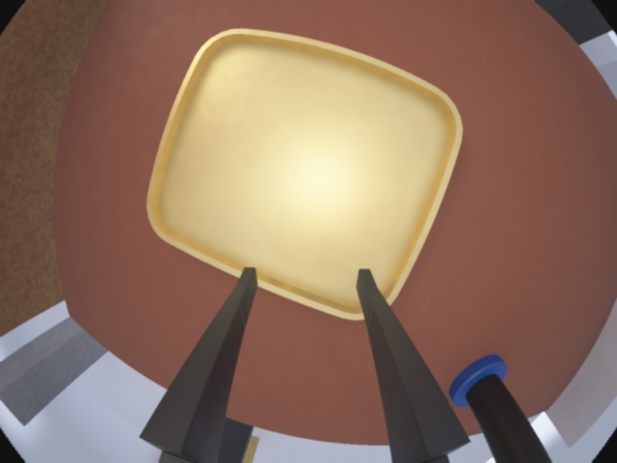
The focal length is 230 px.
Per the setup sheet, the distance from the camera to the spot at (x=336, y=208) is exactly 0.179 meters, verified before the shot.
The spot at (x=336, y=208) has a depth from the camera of 0.179 meters.
